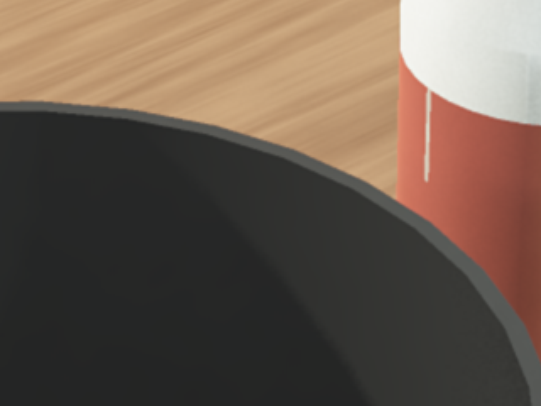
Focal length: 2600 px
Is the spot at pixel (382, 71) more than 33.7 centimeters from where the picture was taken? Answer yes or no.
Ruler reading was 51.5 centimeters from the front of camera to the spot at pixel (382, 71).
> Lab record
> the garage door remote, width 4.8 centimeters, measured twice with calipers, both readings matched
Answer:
Yes.
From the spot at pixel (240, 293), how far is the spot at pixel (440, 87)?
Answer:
Approximately 4.5 centimeters.
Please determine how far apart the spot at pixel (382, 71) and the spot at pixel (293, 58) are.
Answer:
Approximately 1.9 centimeters.
